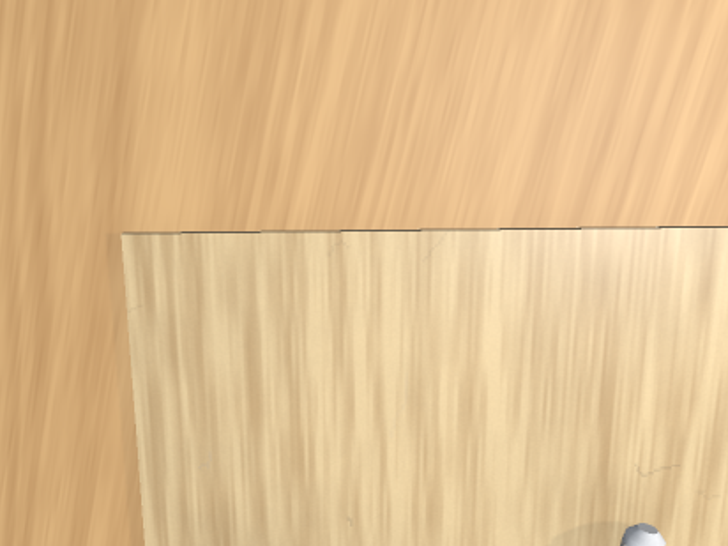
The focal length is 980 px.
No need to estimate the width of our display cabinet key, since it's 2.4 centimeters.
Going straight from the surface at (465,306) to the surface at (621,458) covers 6 centimeters.
